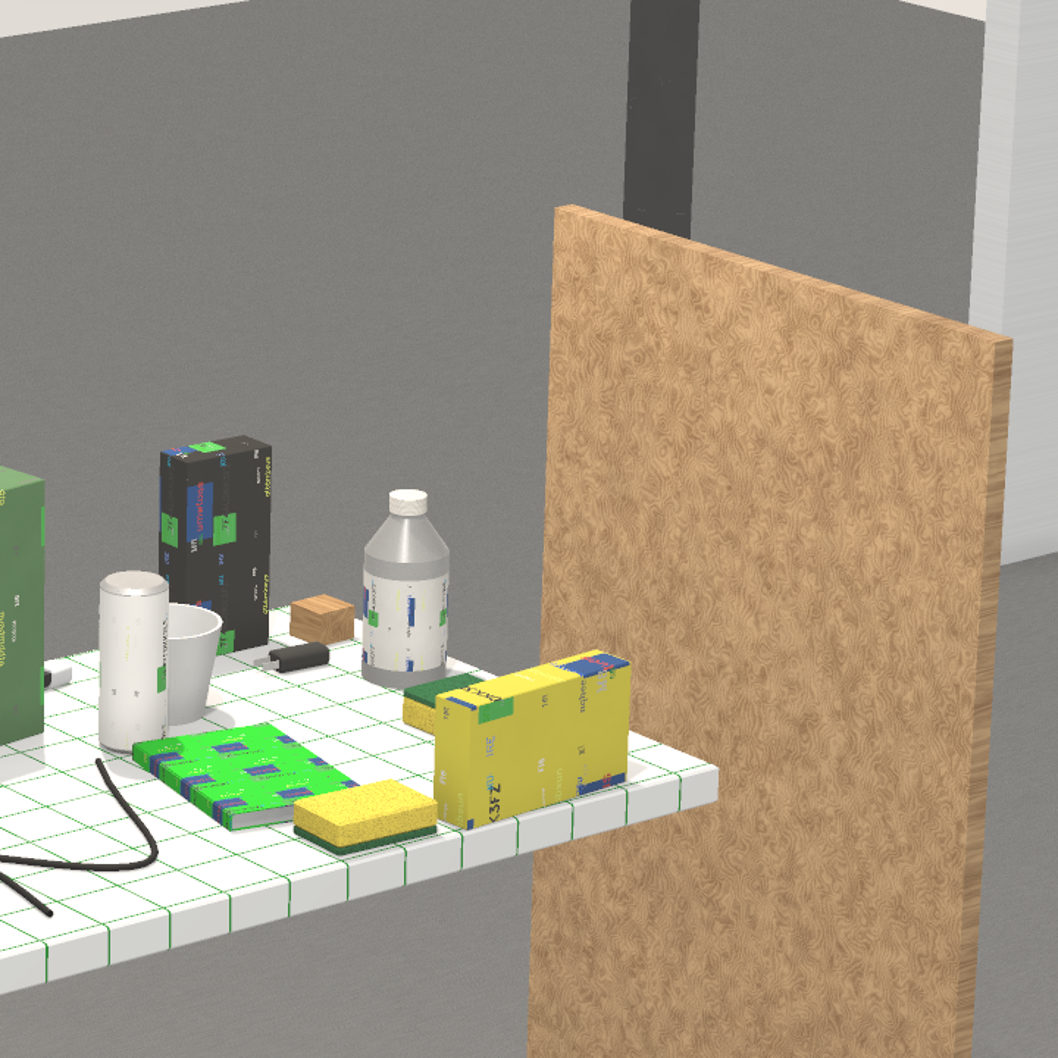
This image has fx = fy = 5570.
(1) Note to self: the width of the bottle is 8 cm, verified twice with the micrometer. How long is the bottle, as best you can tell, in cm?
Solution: 19cm
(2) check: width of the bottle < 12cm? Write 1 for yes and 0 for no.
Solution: 1
